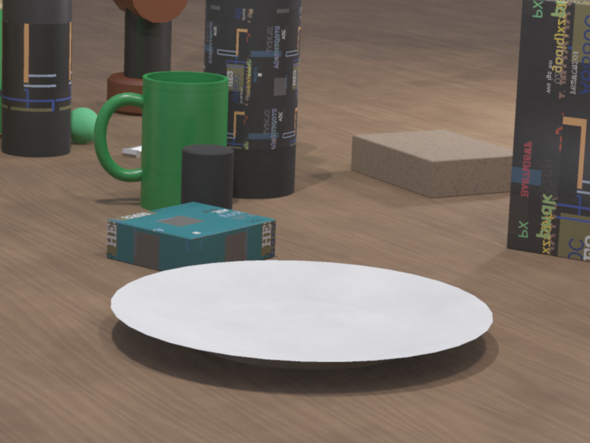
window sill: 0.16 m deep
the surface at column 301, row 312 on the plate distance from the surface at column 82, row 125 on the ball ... 0.584 m
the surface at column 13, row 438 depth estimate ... 0.912 m
